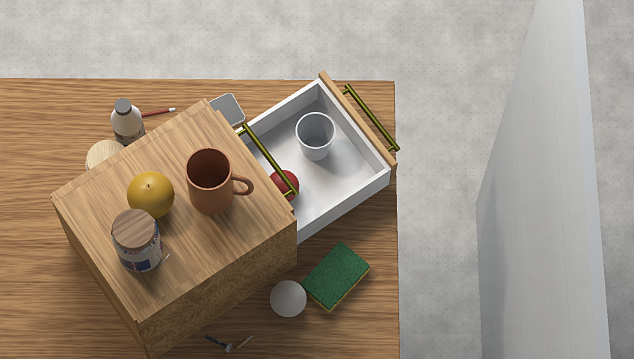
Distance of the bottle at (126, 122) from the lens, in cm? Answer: 264cm.
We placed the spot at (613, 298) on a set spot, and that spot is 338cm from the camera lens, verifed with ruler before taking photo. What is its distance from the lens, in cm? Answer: 338cm.
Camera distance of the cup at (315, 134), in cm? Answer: 276cm.
